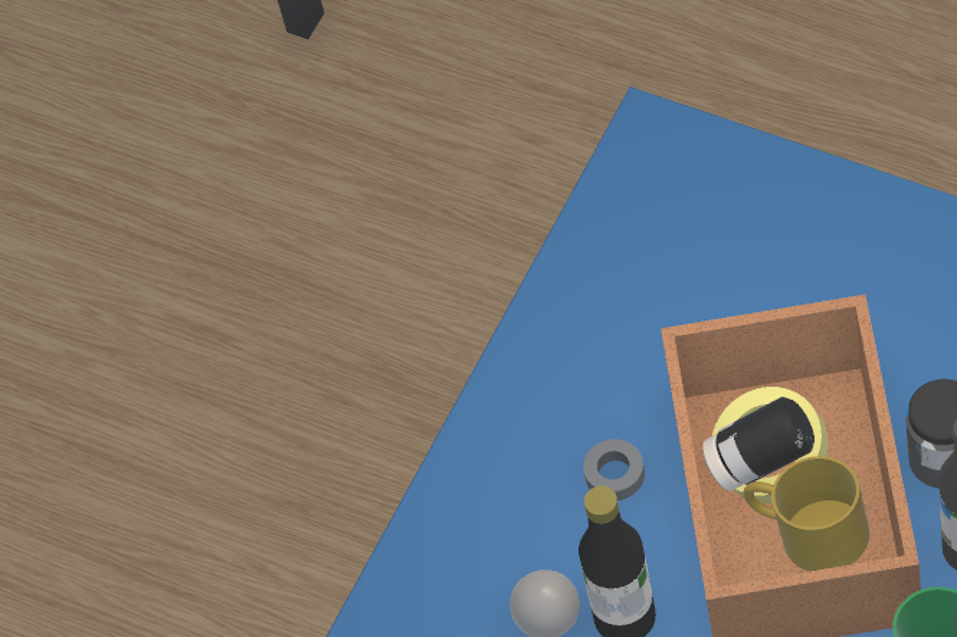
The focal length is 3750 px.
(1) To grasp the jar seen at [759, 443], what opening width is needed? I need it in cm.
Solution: Approximately 6 centimetres
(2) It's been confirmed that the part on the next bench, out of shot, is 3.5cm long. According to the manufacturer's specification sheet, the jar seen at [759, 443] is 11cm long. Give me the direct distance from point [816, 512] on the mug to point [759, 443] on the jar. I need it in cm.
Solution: Approximately 10 centimetres
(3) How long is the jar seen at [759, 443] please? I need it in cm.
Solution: 11 centimetres
